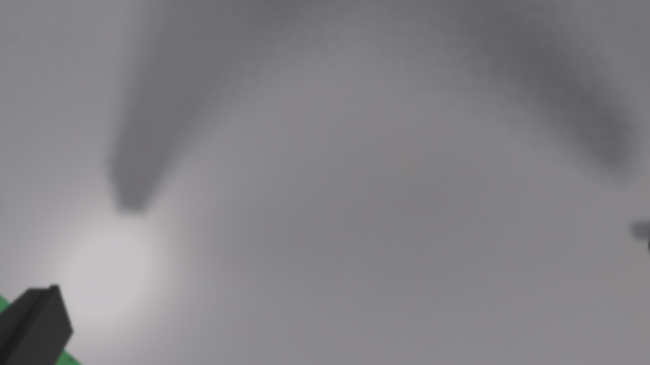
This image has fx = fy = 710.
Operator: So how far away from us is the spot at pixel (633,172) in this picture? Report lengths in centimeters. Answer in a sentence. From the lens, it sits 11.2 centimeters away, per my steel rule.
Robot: It's 11.2 centimeters, as stated.
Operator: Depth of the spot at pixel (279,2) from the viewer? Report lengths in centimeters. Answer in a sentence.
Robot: The depth is 10.4 centimeters.
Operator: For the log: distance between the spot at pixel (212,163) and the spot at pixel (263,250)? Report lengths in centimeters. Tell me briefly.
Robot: Straight line: 1.8 centimeters.
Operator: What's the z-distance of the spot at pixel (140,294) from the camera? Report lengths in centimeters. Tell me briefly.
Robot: Depth: 12.9 centimeters.
